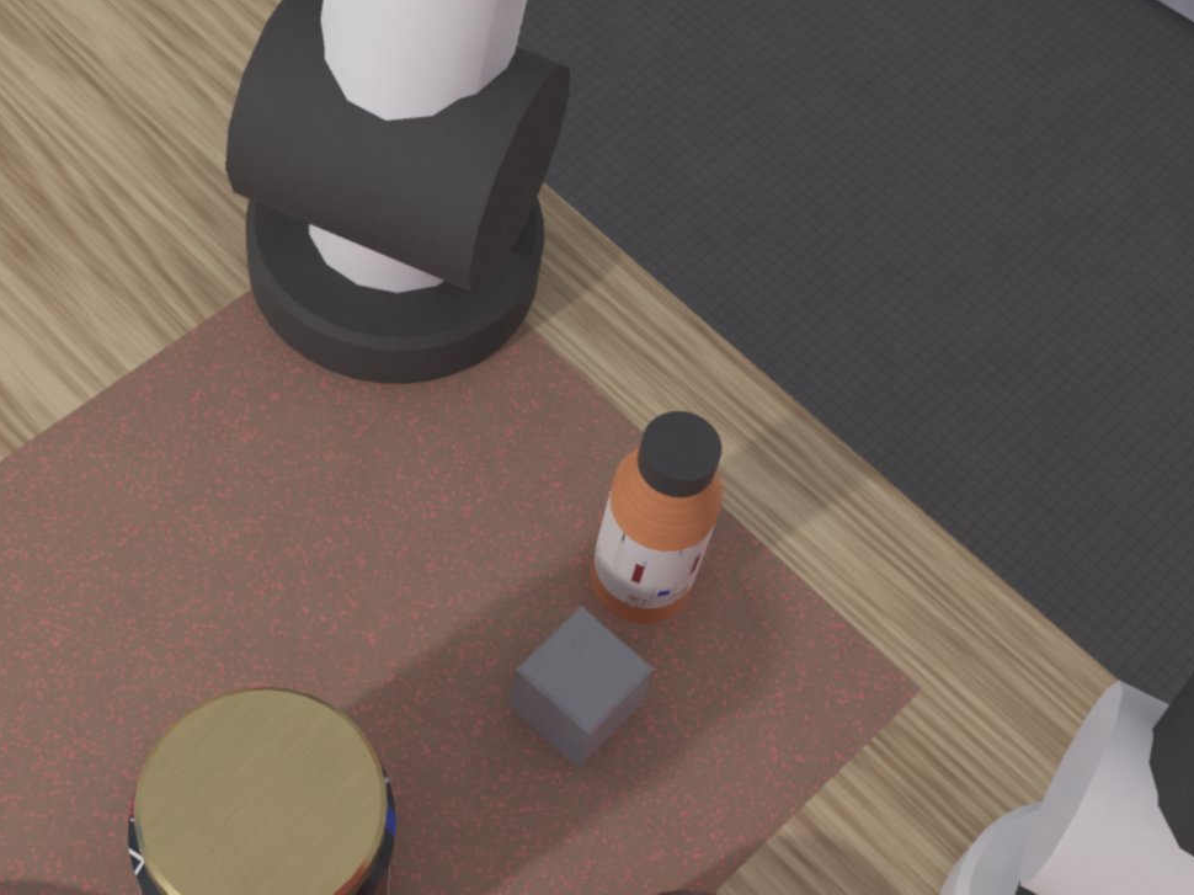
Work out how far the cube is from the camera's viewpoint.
73.8 cm

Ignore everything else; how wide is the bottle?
4.1 cm

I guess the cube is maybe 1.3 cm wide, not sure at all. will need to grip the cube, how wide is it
4.4 cm

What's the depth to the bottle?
72.6 cm

